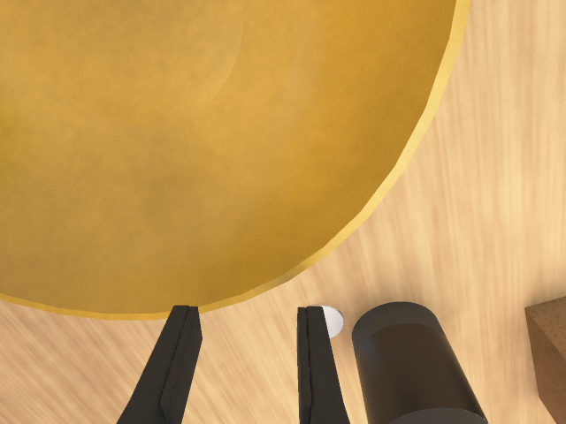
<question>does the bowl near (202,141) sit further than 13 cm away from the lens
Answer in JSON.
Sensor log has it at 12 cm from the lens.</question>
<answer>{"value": false}</answer>
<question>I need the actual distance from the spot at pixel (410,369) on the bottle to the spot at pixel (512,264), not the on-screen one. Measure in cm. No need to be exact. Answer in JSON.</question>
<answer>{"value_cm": 6}</answer>
